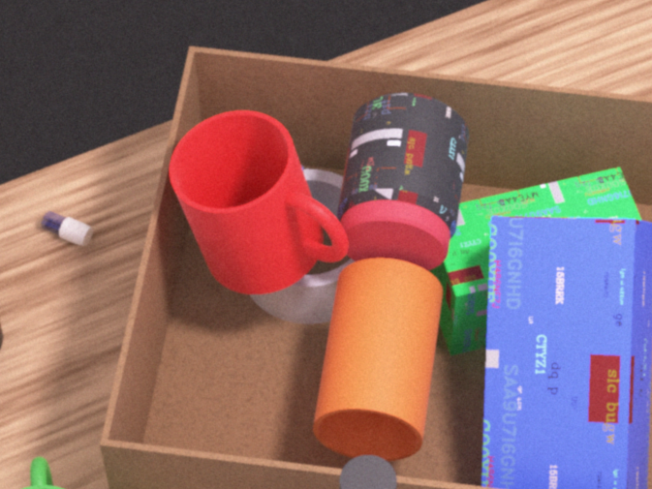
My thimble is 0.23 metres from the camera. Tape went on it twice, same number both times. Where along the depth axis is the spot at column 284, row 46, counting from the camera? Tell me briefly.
Estimated at 2.6 metres.

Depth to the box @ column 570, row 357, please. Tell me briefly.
The depth is 1.26 metres.

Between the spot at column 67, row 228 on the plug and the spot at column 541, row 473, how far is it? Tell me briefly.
About 0.38 metres.

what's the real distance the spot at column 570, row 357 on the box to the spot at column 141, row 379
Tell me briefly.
approx 0.27 metres

